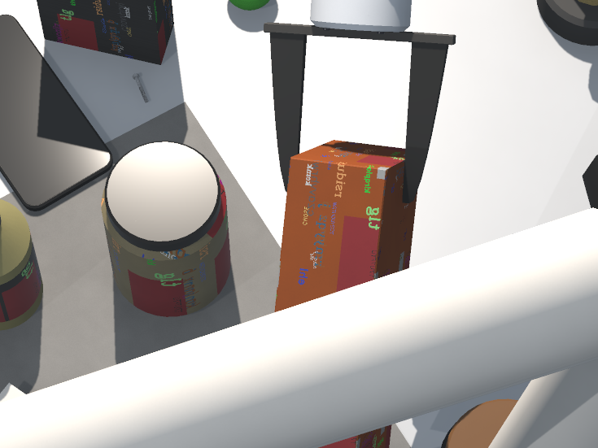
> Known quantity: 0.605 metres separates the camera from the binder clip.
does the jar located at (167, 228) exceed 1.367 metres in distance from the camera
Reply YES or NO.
YES
